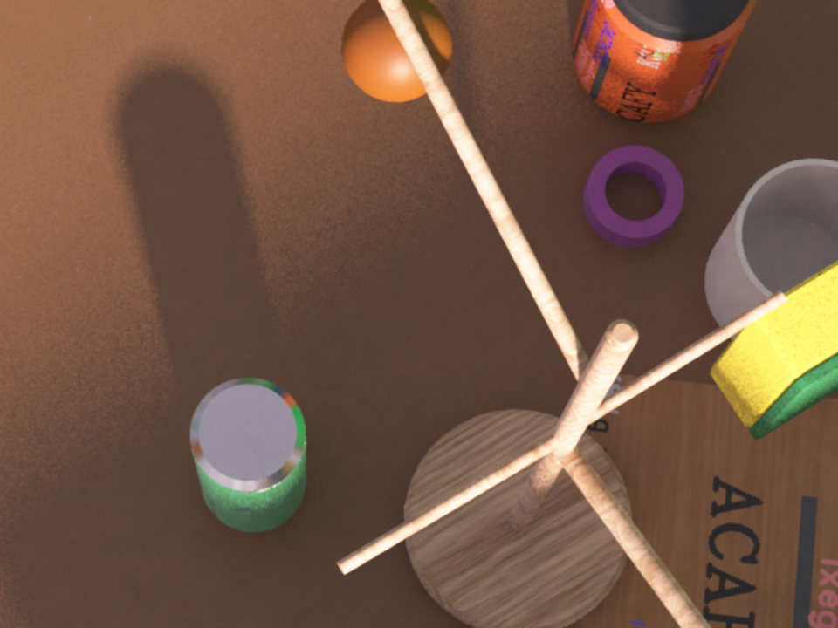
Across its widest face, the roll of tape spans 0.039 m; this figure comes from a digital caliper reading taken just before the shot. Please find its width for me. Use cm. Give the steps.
Physical size ~ 3.9 cm (your figure)
No estimate is needed, so the answer is 3.9 cm.
